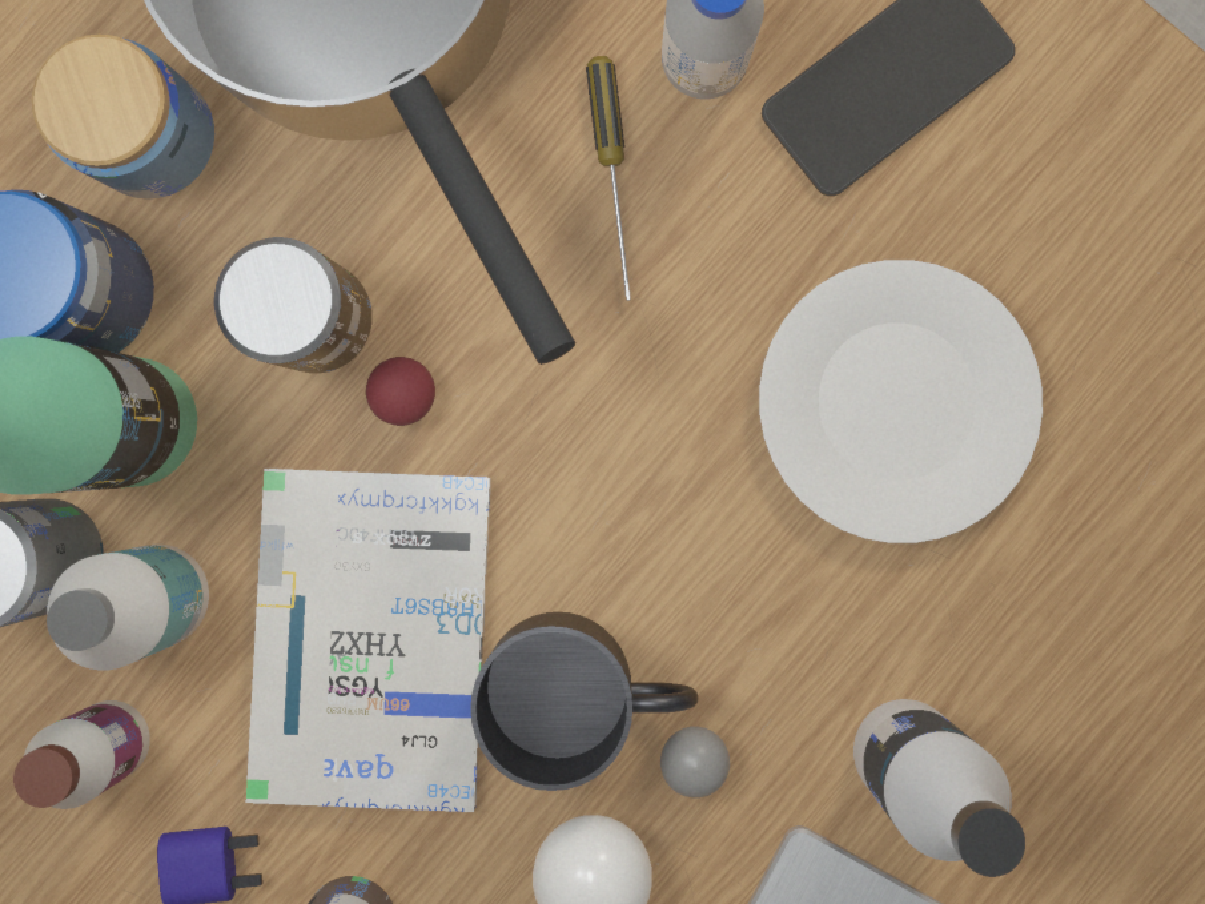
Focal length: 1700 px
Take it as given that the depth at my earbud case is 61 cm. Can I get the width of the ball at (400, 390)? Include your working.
Depth ≈ 96.8 cm
Edge pixels: (366, 391), (434, 391)
Apparent span = 434 − 366 = 68 px
Actual span = depth × apparent span / focal length = 96.8 × 68 / 1700 = 3.9 cm
